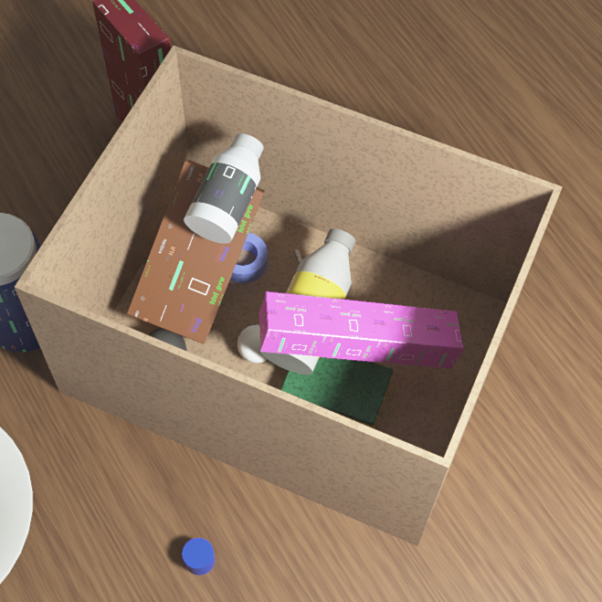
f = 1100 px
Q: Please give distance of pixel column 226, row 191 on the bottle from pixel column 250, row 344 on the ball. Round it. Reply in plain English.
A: It comes to 17 cm.
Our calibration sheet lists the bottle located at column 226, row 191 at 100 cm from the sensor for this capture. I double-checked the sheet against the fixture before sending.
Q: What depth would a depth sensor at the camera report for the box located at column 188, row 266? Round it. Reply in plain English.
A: 107 cm from the camera.
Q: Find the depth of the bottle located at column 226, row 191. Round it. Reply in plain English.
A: No need to estimate: it's 100 cm.
